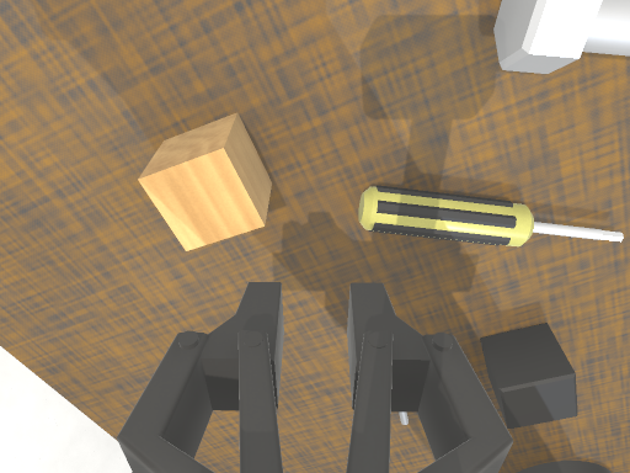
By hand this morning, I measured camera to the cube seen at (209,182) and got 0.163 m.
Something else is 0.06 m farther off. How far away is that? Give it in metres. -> 0.223
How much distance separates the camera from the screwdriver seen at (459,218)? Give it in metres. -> 0.189
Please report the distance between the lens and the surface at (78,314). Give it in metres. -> 0.247
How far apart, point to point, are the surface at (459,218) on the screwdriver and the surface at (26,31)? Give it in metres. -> 0.178
